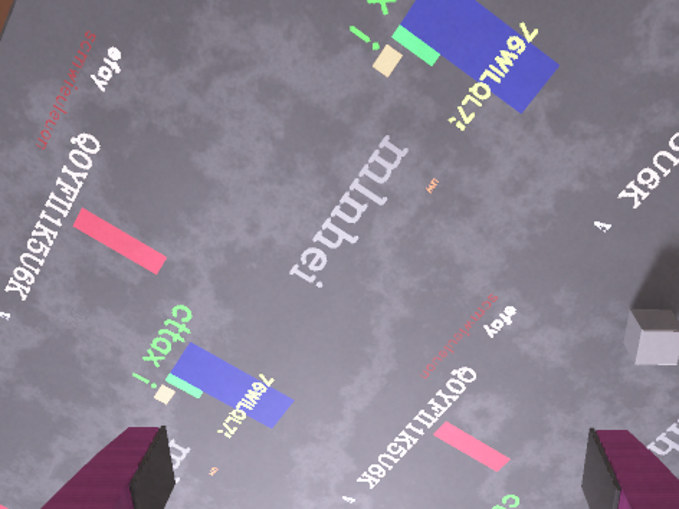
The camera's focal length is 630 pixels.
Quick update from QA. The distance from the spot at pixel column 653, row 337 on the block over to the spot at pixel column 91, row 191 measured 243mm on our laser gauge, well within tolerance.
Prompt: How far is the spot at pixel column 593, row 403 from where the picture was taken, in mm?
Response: 292mm from the camera.

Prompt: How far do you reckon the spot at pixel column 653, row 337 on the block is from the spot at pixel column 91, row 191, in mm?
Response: I get 243mm.

